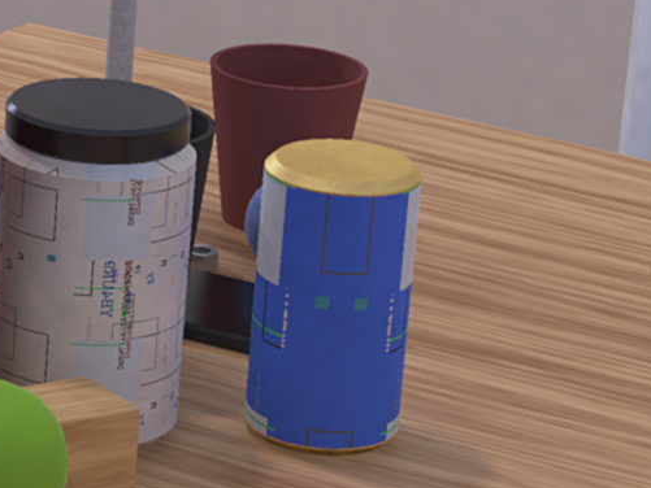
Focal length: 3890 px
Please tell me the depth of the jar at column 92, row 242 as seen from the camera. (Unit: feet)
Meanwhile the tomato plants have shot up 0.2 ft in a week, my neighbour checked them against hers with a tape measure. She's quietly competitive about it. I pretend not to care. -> About 5.2 ft
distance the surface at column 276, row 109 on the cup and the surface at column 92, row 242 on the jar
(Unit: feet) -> About 1 ft
